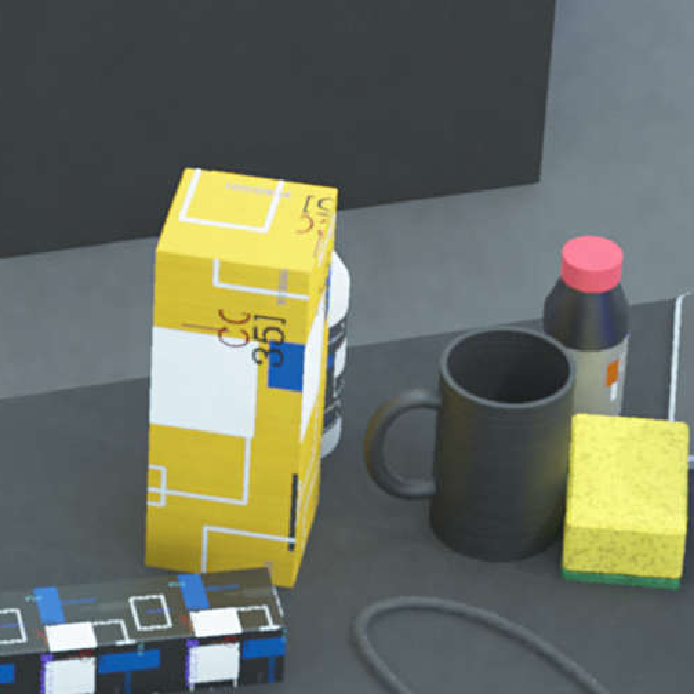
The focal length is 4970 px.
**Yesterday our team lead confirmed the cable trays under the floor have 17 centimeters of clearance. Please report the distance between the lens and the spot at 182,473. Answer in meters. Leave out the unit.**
2.43

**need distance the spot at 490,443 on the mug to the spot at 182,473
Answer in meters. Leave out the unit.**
0.15

